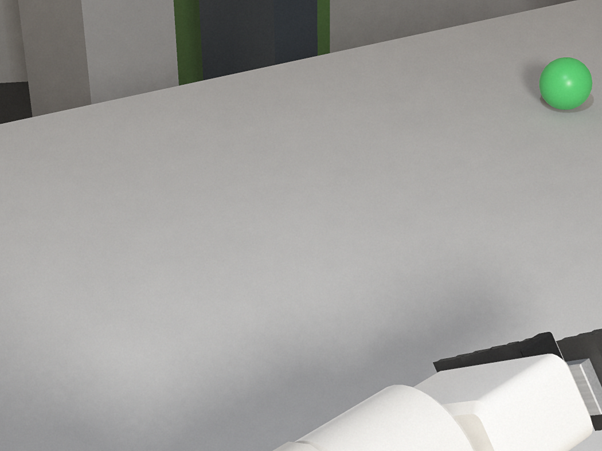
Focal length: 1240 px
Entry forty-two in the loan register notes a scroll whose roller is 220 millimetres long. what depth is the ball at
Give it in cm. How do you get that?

Physical size ≈ 4.2 cm
Opposite edges: (539, 83), (591, 83)
Size in the image = 591 − 539 = 52 px
Depth = focal length × physical size ÷ size in the image = 1240 × 4.2 ÷ 52 = 100.2 cm
